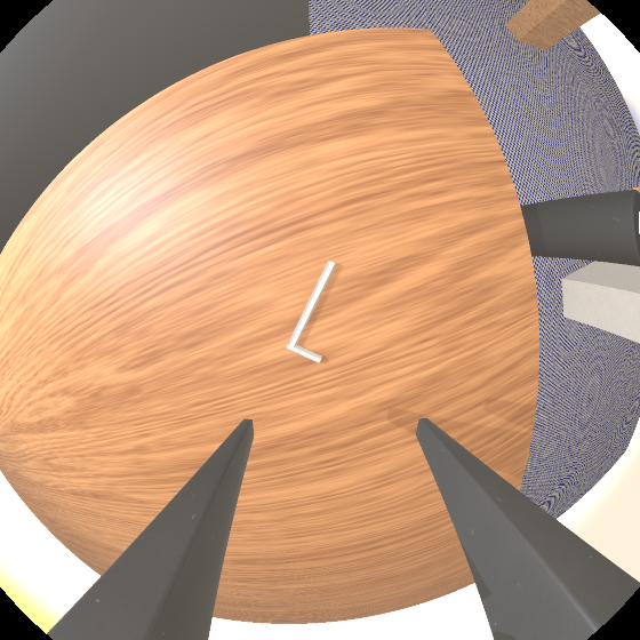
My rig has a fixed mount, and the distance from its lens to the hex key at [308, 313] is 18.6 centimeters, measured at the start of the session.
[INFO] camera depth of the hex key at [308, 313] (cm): 18.6
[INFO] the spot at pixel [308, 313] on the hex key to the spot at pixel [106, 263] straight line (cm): 19.1
